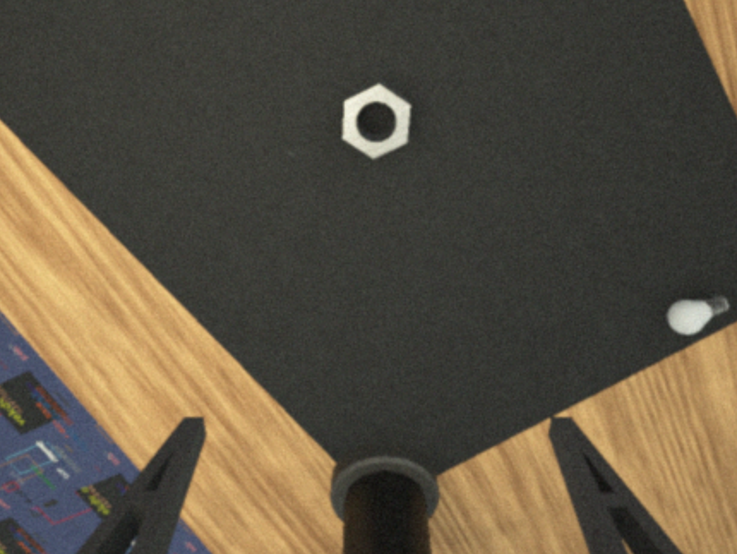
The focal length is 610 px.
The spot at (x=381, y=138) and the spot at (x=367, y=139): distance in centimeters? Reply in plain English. About 1.1 cm, straight-line.
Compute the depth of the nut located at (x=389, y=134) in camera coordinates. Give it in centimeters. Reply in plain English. Maybe 37.1 cm.
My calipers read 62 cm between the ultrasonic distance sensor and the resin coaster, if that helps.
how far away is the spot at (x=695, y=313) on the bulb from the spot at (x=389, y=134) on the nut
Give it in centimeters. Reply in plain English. approx 24.5 cm
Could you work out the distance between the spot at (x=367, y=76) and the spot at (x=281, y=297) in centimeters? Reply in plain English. roughly 16.6 cm
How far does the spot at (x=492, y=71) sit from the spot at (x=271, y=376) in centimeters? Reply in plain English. 27.1 cm or so.
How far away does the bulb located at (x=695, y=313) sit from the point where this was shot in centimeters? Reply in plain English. 42.5 cm, roughly.
